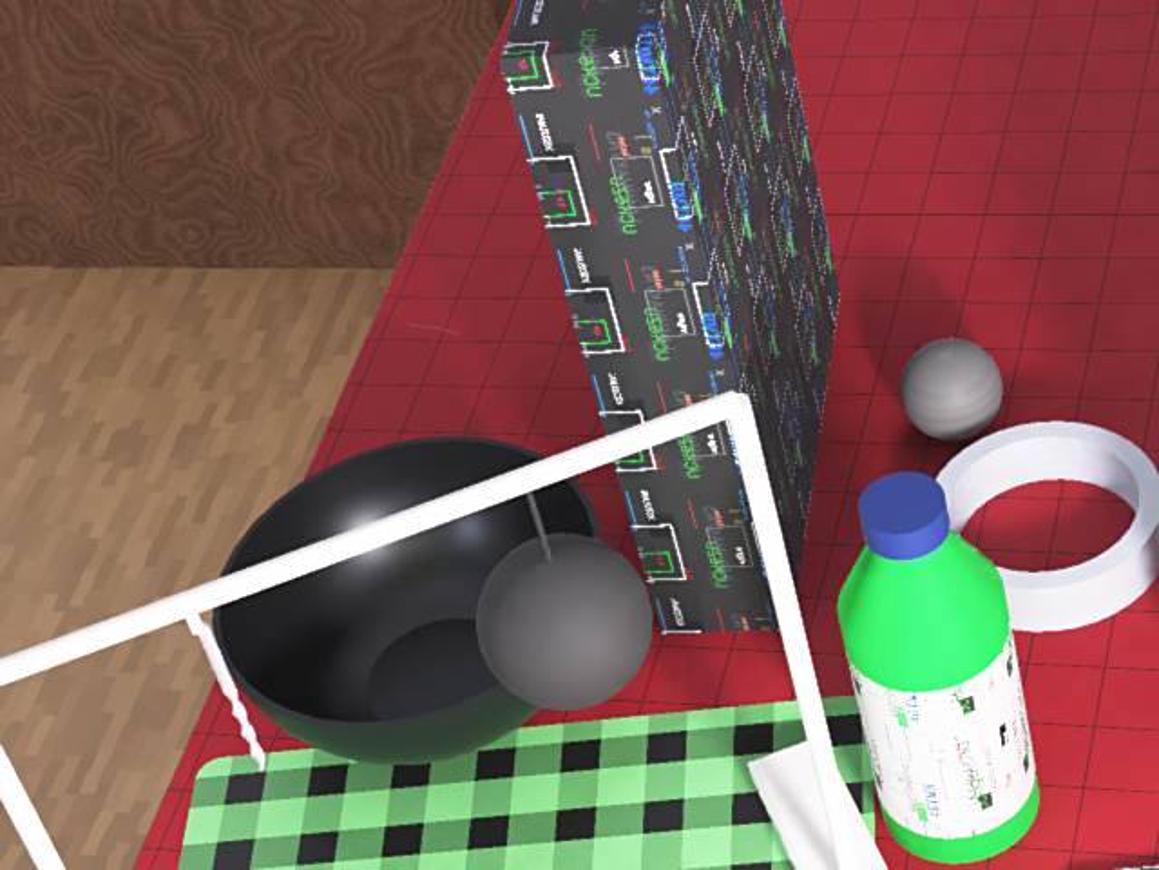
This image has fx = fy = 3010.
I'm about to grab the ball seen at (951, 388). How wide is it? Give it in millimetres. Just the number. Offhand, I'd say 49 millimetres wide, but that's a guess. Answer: 42
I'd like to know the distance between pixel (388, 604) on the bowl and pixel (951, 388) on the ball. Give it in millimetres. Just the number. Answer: 251
